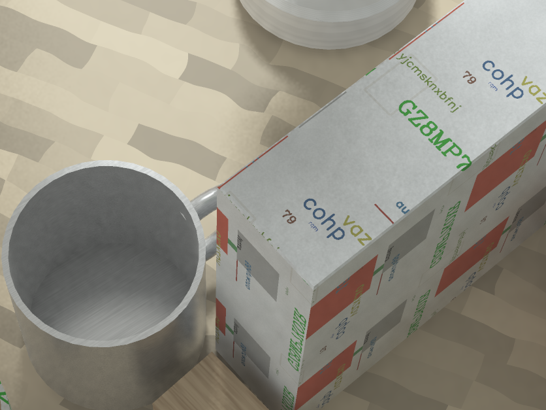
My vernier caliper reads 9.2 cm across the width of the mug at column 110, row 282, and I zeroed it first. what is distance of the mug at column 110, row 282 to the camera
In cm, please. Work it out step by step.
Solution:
True size = 9.2 cm (as stated)
Endpoints: (3, 271), (205, 298)
Size in pixels = √((205 − 3)² + (298 − 271)²) = 204 px
Focal length ≈ 1560 px
Distance from the camera = focal length × true size / size in pixels = 1560 × 9.2 / 204 = 70.4 cm
